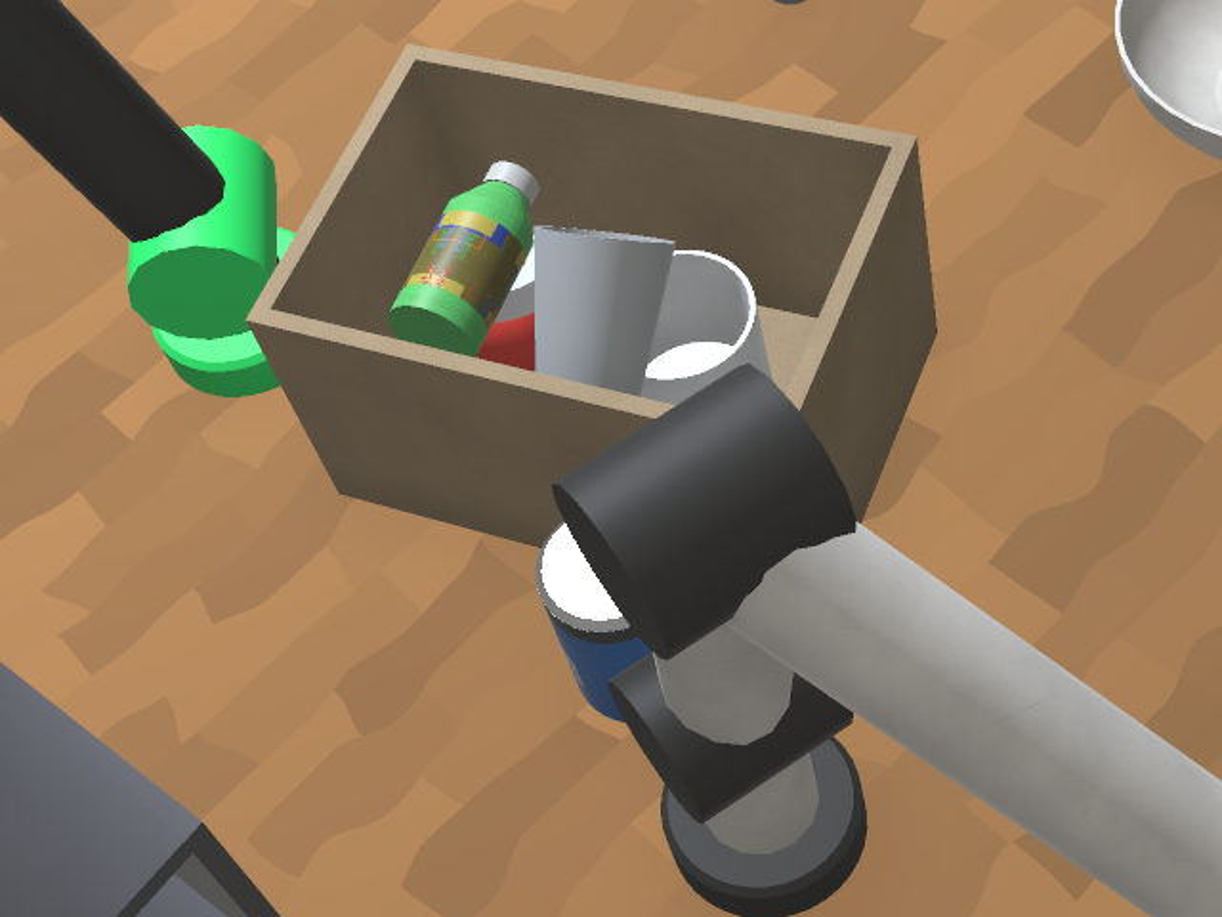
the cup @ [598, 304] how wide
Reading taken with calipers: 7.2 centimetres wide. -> 7.2 centimetres
